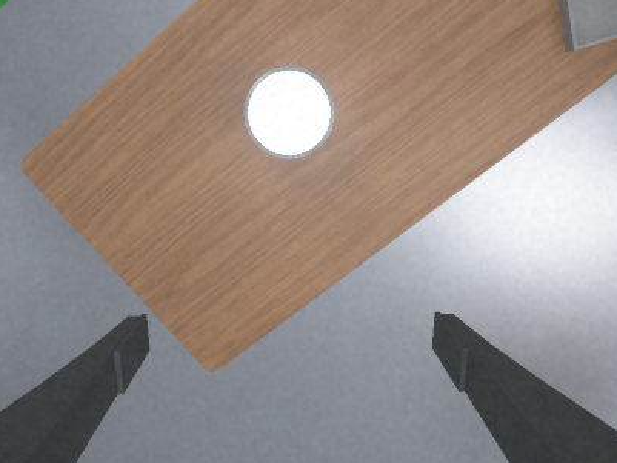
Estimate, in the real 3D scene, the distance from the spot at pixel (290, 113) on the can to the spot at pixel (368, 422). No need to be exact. Around 40 cm.
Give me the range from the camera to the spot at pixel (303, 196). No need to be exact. Around 46 cm.
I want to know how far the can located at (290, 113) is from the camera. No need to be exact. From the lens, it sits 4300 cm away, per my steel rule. It looks closer to 33 cm, so I'd double-check that 4300 cm.
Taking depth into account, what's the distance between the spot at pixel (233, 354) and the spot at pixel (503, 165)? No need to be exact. Around 38 cm.
